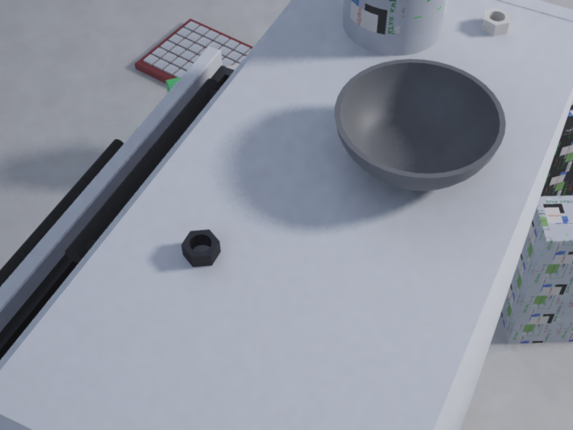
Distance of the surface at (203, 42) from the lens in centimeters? 128.4 centimetres
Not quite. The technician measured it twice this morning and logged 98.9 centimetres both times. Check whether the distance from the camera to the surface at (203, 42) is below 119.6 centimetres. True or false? true
